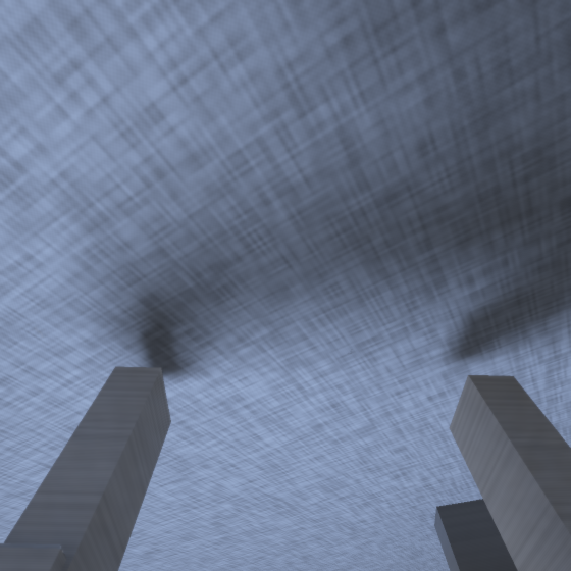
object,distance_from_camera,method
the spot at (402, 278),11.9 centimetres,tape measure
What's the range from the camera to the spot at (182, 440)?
17.5 centimetres
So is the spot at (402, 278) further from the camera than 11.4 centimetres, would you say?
Yep
